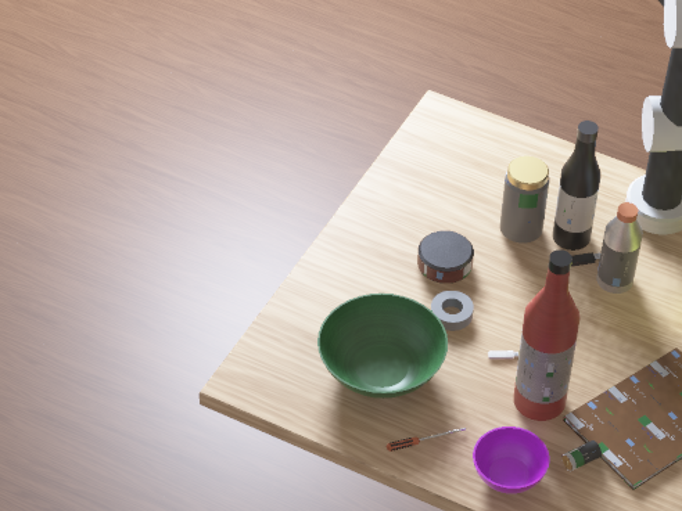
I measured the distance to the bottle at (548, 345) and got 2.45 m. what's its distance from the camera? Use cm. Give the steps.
Distance from the camera: about 245.0 cm (from the question)
There's nothing to calculate: the depth is 245.0 cm.
